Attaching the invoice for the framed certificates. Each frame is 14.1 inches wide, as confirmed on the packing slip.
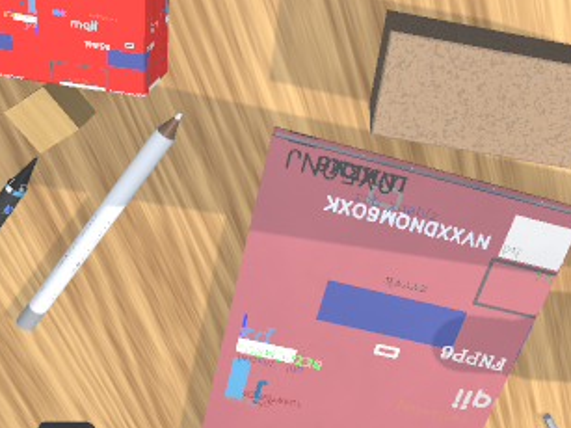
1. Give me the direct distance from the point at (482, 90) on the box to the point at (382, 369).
6.4 inches.
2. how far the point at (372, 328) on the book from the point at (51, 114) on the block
6.7 inches.
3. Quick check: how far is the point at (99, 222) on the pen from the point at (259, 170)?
3 inches.
